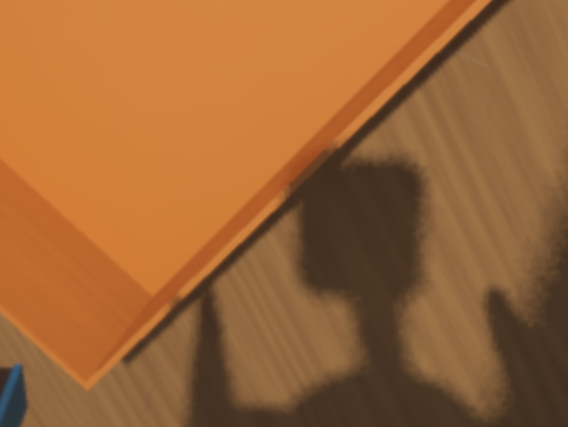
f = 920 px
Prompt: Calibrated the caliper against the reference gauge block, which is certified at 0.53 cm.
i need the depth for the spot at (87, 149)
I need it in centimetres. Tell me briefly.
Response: Roughly 30.8 cm from the viewpoint.

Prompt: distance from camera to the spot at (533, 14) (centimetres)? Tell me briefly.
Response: 24.7 cm, roughly.

